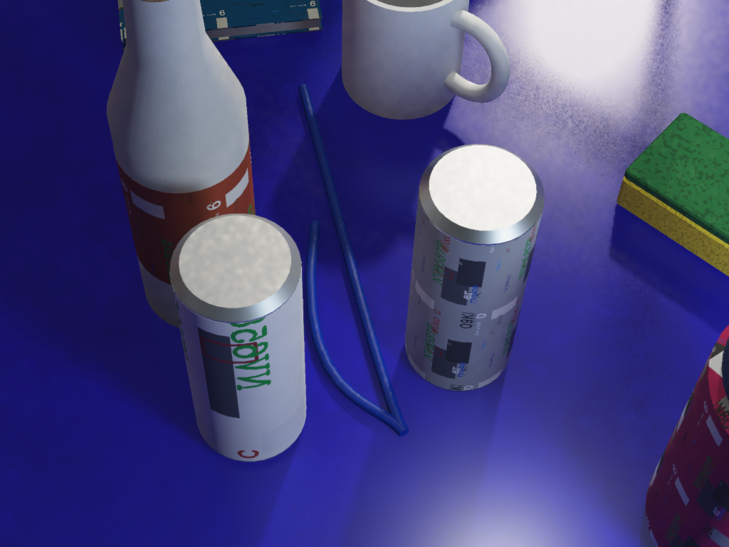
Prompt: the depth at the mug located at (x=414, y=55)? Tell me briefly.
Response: Roughly 702 mm.

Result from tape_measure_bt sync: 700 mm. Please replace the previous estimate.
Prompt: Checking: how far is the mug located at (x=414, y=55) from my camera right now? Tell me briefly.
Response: 700 mm.

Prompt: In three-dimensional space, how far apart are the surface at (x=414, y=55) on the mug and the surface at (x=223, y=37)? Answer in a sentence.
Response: It comes to 134 mm.

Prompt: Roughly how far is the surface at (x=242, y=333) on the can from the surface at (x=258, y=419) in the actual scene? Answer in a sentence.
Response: It comes to 74 mm.

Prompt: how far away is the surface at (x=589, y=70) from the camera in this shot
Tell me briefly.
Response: 767 mm.

